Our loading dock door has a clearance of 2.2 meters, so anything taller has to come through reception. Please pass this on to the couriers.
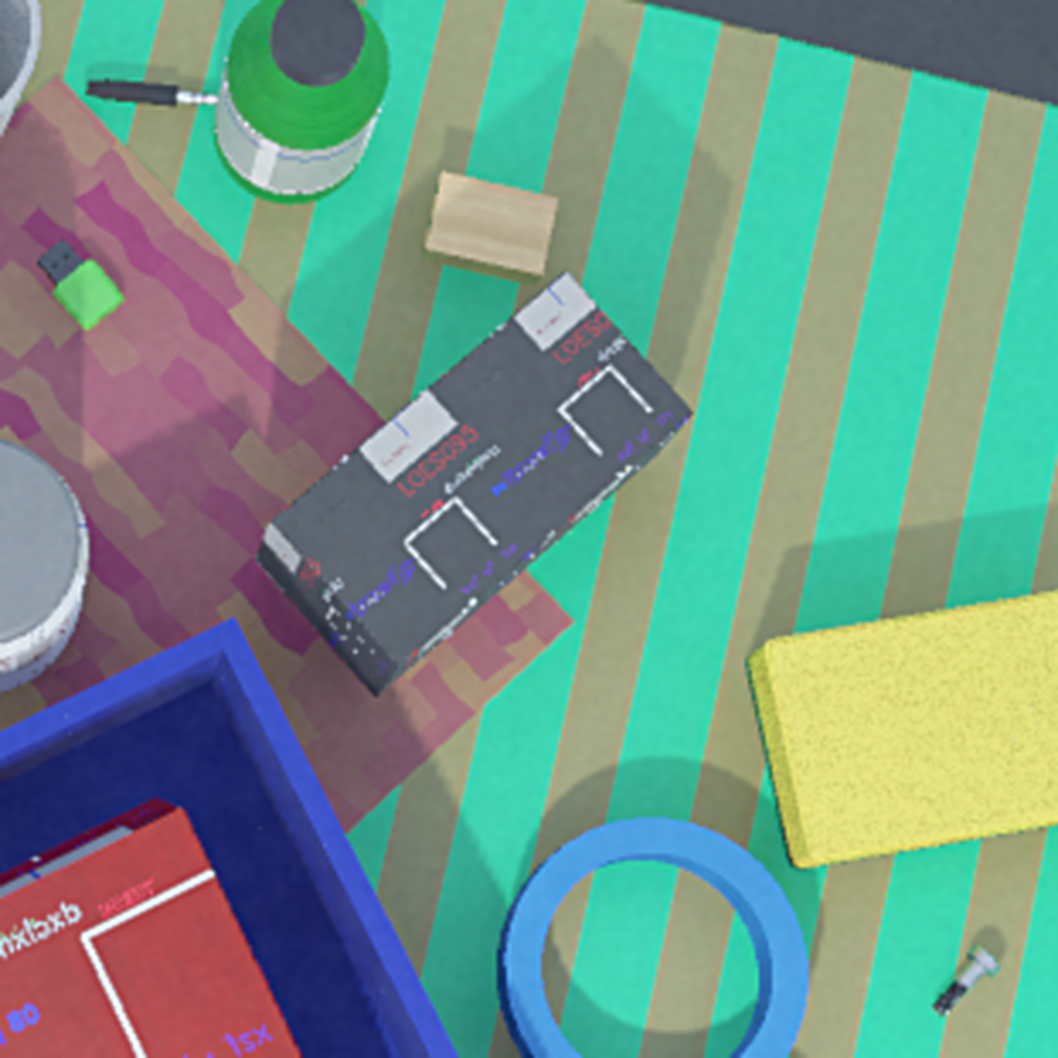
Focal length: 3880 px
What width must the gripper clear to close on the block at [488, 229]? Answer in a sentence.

For the block at [488, 229], the width is 0.04 meters.

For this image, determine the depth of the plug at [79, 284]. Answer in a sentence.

The camera sees the plug at [79, 284] at a depth of 1.34 meters.

